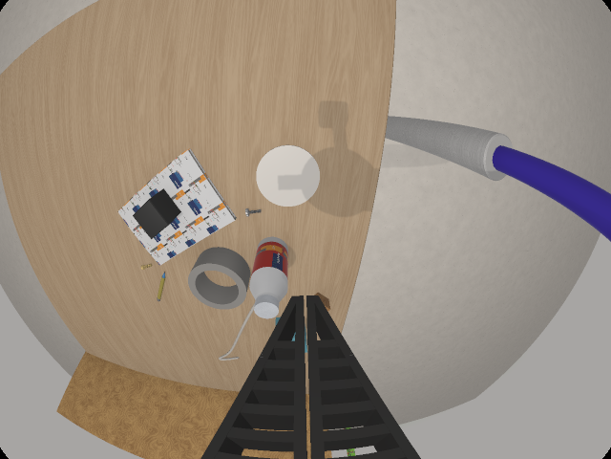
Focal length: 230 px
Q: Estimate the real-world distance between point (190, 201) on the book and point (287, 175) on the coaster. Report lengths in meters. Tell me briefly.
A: The distance is about 0.154 m.
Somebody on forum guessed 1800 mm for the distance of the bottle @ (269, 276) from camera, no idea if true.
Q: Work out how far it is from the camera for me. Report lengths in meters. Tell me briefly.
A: Roughly 0.288 m from the viewpoint.
